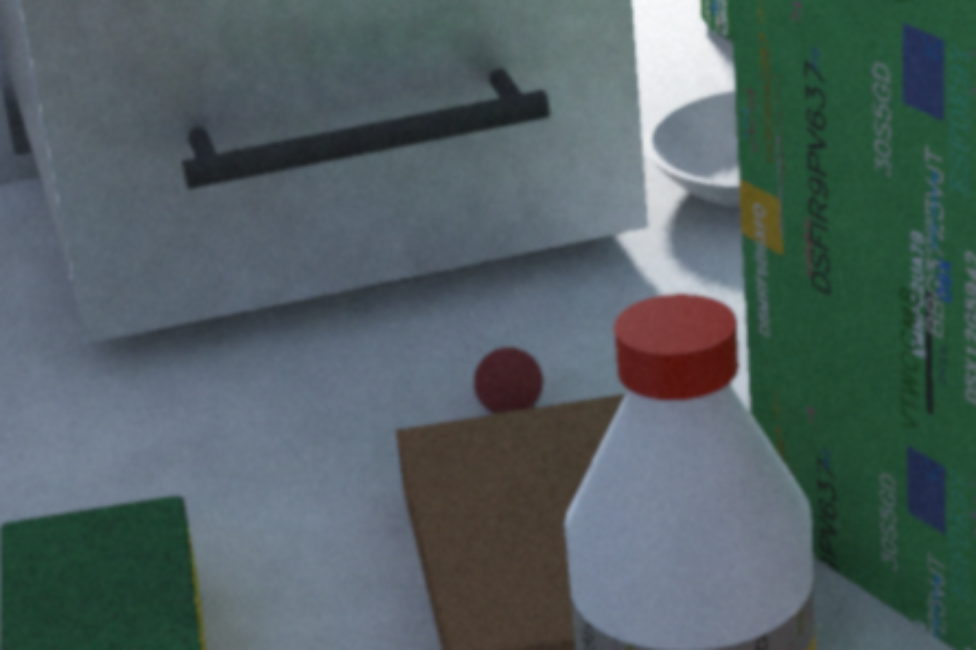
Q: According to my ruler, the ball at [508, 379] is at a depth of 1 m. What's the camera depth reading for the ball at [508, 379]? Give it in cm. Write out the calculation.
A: Distance from the camera = 100.0 cm (from the question)
No estimate is needed, so the answer is 100.0 cm.
